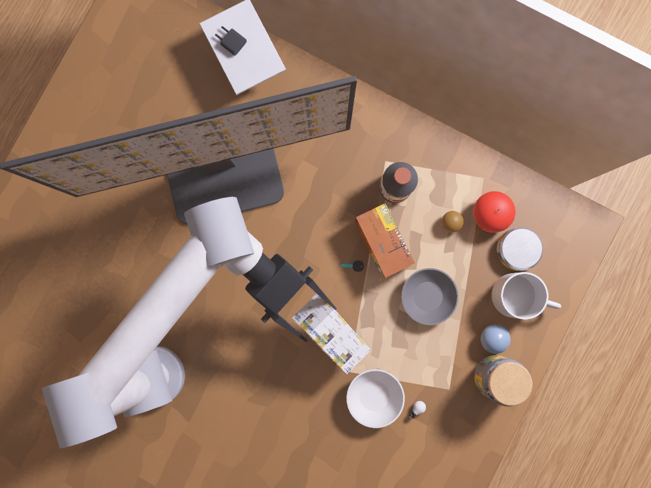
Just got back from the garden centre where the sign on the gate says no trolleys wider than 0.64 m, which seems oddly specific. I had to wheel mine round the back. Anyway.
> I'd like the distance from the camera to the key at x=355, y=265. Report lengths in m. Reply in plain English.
I'd say 1.49 m.
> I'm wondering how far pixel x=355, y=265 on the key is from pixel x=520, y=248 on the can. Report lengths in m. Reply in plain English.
Close to 0.32 m.
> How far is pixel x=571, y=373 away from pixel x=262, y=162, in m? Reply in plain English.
That's roughly 1.37 m.
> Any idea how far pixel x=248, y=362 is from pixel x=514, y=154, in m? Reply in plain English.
~1.01 m
